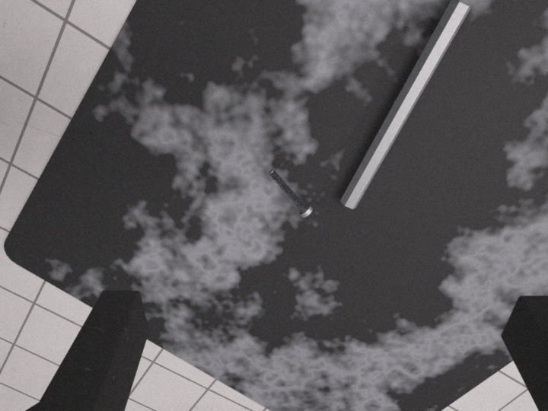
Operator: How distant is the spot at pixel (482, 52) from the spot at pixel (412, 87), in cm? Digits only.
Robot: 2.7
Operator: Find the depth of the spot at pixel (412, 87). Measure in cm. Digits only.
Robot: 15.3
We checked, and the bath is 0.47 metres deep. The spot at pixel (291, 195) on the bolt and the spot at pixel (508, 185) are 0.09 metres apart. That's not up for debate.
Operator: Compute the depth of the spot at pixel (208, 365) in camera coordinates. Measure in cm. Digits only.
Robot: 23.7
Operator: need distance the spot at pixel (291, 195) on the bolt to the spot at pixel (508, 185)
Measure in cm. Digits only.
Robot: 9
